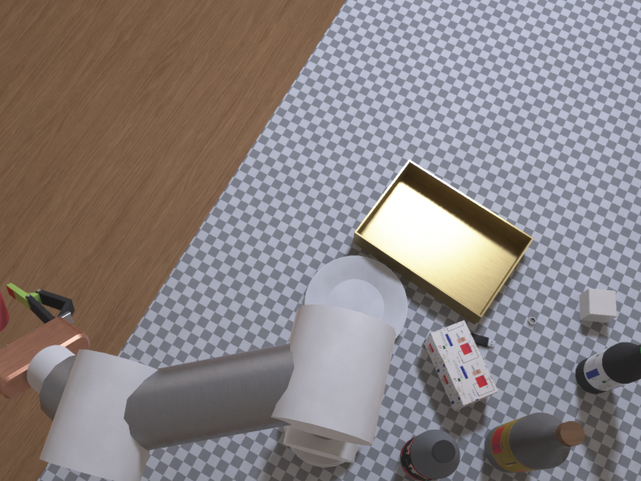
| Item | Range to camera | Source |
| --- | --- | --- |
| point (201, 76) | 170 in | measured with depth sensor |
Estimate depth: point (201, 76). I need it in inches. 170
